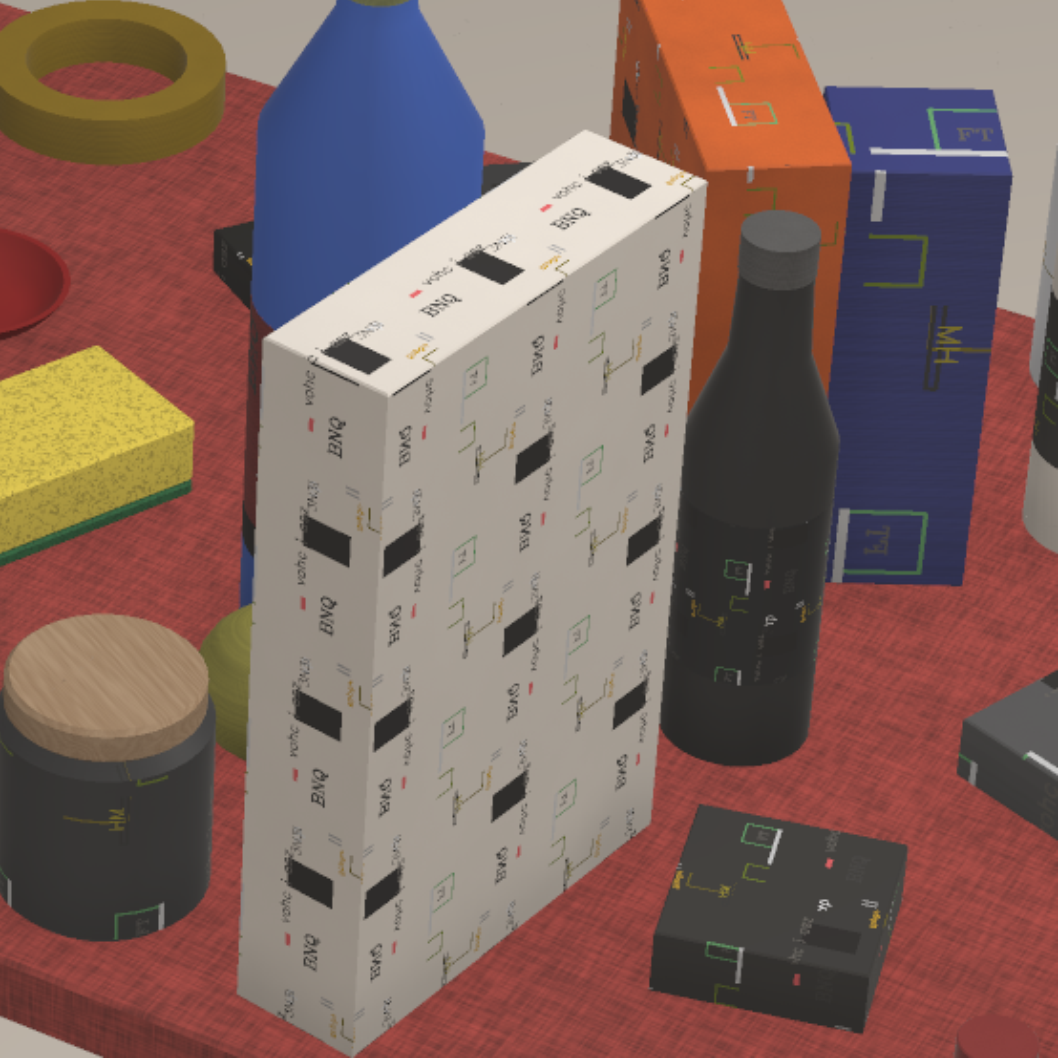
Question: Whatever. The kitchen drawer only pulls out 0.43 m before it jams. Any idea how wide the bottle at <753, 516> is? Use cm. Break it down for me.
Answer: Depth ~ 217.0 cm
Edges: (680, 481), (833, 495)
Size in pixels = sqrt((833 - 680)**2 + (495 - 481)**2) = 154 px
Focal length ~ 5640 px
Real size = depth * size in pixels / focal length = 217.0 * 154 / 5640 = 5.9 cm
